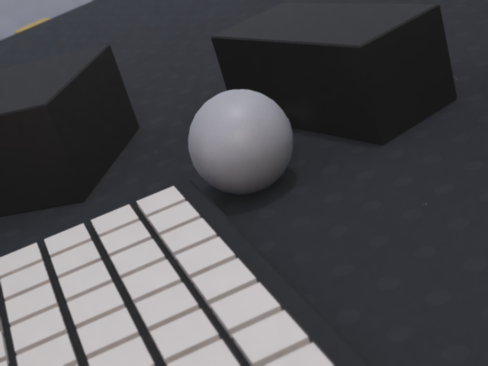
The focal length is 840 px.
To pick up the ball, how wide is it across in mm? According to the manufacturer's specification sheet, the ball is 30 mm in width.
30 mm.

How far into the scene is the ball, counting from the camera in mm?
~233 mm.

